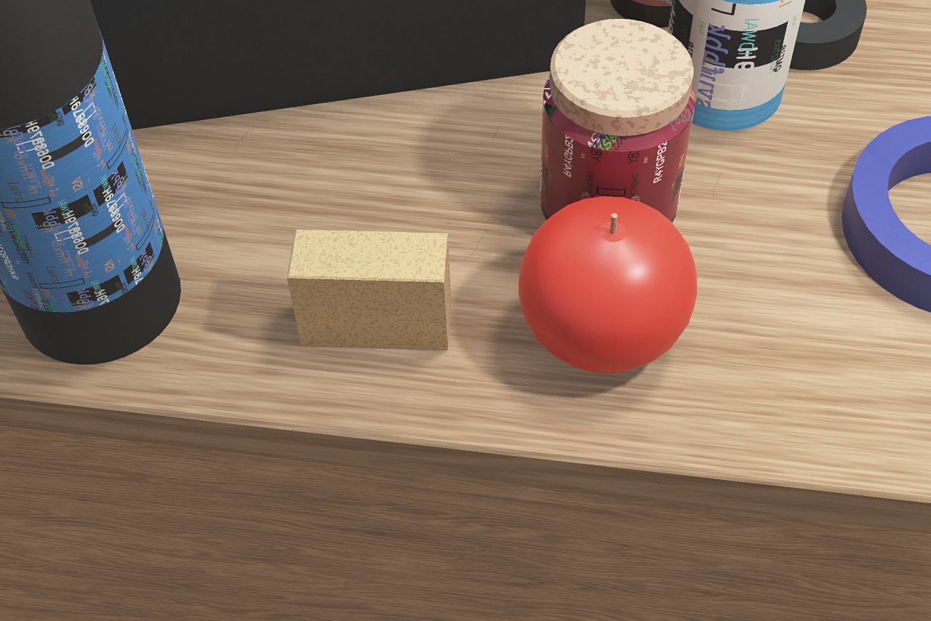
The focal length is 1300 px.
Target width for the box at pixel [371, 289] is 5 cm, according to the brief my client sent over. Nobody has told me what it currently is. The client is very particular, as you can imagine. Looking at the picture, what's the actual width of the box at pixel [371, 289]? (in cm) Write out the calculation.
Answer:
Depth ≈ 55.8 cm
Opposite edges: (288, 287), (450, 291)
Apparent size = √((450 - 288)² + (291 - 287)²) = 162 px
Actual size = depth · apparent size / focal length = 55.8 · 162 / 1300 = 7.0 cm
